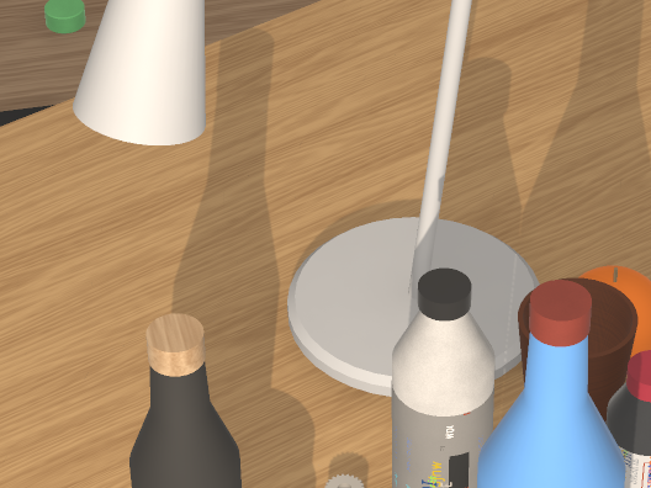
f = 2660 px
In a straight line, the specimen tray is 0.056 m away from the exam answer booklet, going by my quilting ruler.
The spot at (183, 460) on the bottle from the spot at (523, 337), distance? about 0.25 m
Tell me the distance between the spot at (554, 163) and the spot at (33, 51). about 1.48 m
